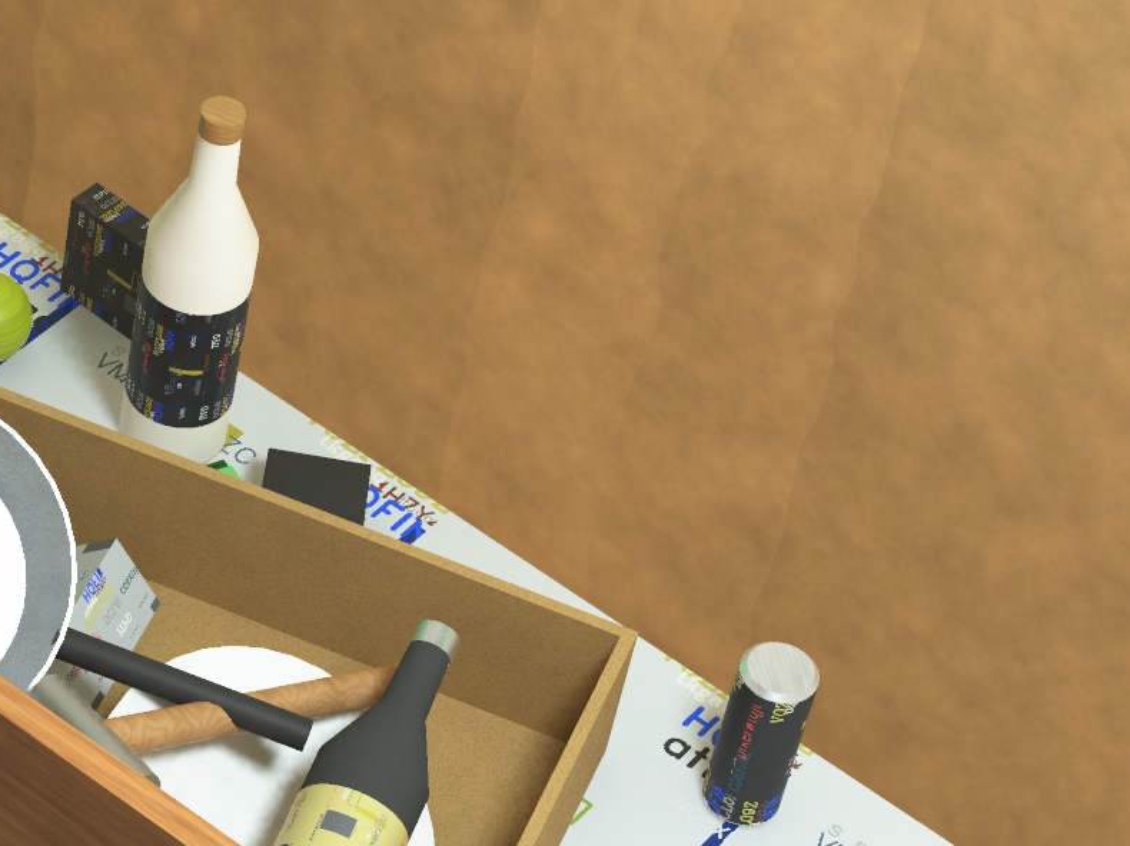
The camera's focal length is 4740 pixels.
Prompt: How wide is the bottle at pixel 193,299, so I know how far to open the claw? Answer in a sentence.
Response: Edge to edge, the bottle at pixel 193,299 spans 0.07 m.

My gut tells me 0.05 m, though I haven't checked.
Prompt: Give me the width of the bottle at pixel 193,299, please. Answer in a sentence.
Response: Edge to edge, the bottle at pixel 193,299 spans 0.07 m.

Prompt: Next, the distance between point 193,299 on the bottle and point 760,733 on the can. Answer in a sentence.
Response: The direct distance between point 193,299 on the bottle and point 760,733 on the can works out to 0.48 m.

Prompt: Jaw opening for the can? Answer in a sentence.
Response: The physical width of the can comes out to 0.05 m.

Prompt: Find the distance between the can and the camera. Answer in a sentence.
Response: Measured from the camera, the can is 3.1 m away.

